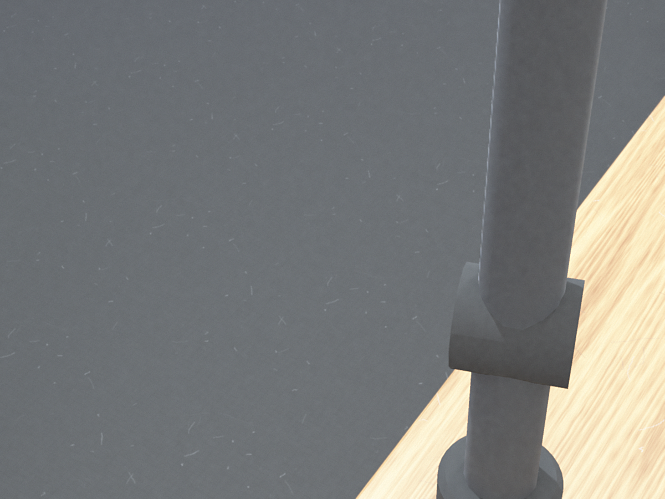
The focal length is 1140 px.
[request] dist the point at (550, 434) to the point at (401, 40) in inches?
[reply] 81
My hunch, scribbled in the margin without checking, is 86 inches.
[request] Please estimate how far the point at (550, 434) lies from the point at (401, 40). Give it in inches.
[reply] 81
